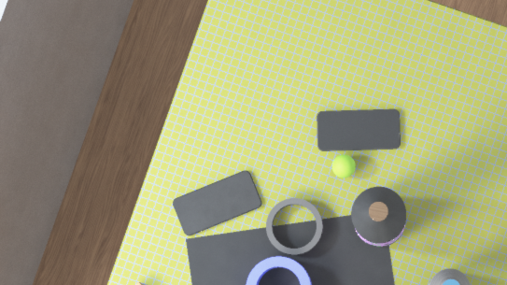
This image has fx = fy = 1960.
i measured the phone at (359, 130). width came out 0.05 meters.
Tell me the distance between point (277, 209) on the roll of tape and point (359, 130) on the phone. 0.14 meters
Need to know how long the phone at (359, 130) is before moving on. 0.1 meters
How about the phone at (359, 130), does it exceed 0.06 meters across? no
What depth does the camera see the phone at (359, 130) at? 2.49 meters
